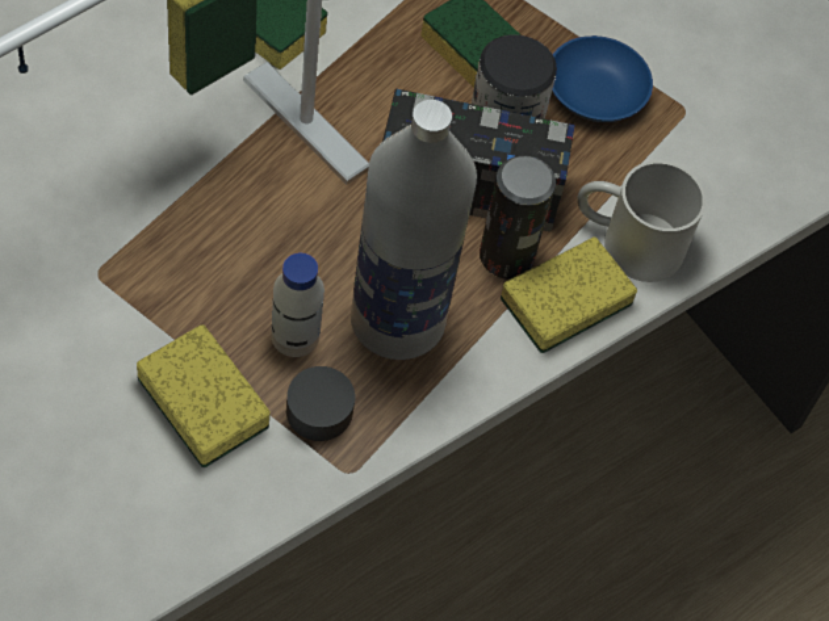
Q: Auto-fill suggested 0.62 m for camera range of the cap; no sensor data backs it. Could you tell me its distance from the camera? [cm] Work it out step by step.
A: Actual size ≈ 5.8 cm
Opposite edges: (287, 403), (354, 403)
Size in pixels = 354 - 287 = 67 px
Focal length ≈ 1710 px
Depth = focal length · actual size / size in pixels = 1710 · 5.8 / 67 = 148.0 cm
